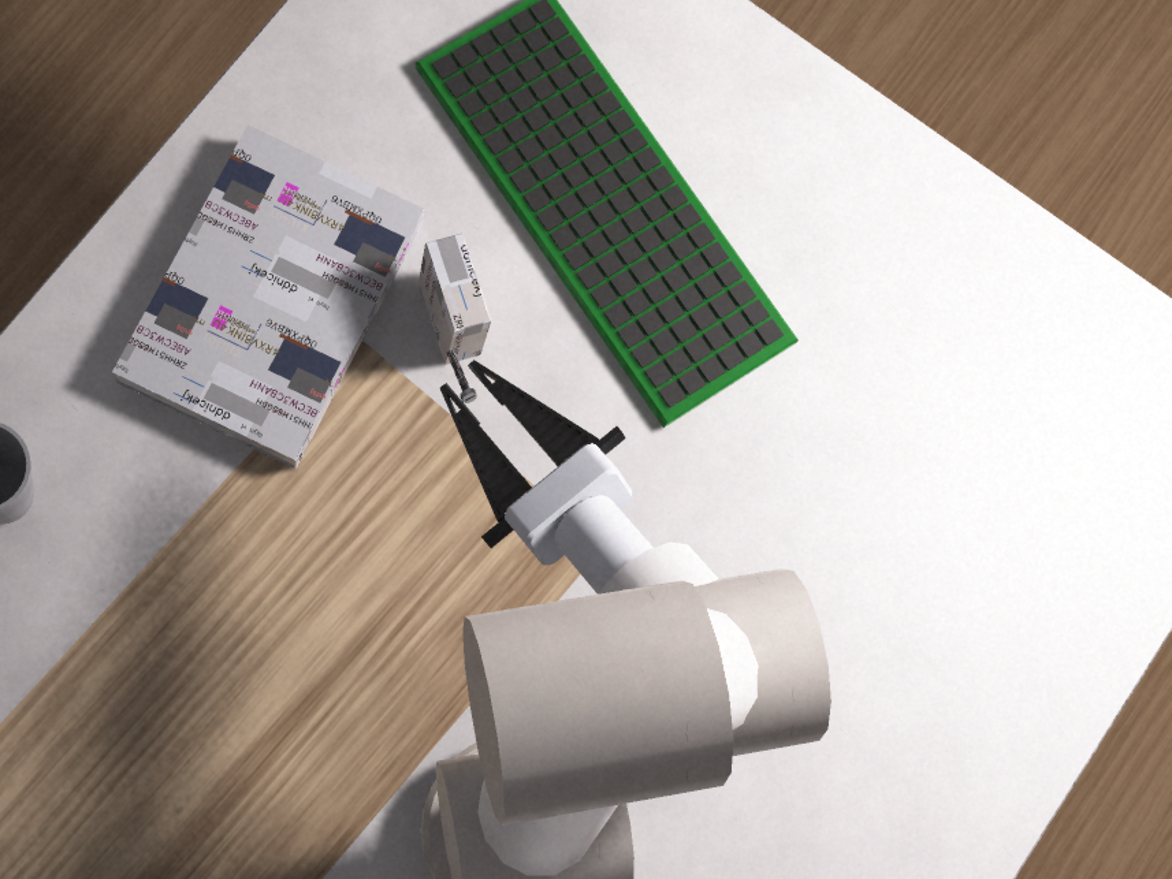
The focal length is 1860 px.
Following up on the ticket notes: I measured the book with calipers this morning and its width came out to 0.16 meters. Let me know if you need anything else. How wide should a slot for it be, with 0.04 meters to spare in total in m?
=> 0.2 meters
